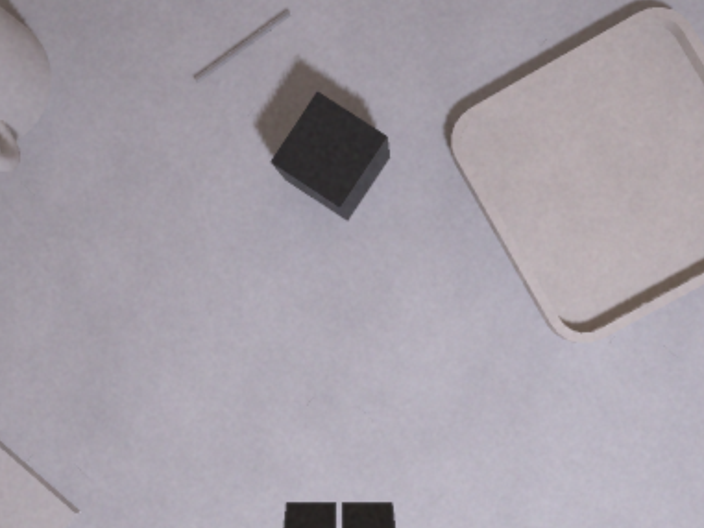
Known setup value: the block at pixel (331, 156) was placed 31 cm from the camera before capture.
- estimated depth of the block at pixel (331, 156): 31 cm
